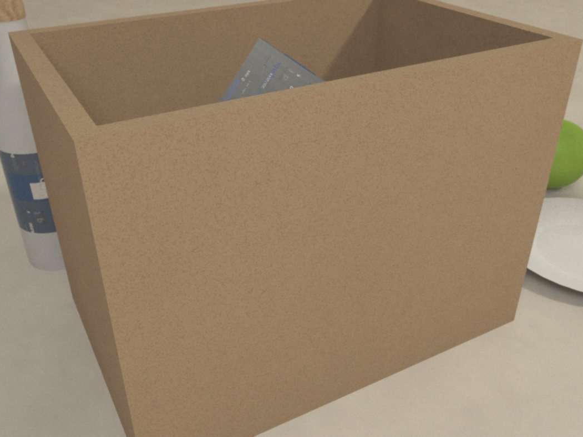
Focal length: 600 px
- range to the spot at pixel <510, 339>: 45.9 centimetres
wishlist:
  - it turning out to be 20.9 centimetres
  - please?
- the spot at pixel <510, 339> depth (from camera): 45.9 centimetres
